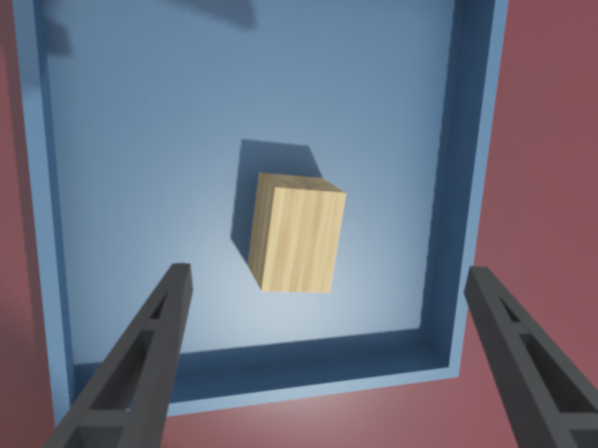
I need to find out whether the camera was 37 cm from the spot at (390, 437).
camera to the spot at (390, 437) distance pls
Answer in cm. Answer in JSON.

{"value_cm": 30.2}

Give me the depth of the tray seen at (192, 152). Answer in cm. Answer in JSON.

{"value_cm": 22.7}

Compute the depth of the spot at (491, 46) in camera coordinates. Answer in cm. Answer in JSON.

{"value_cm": 22.5}

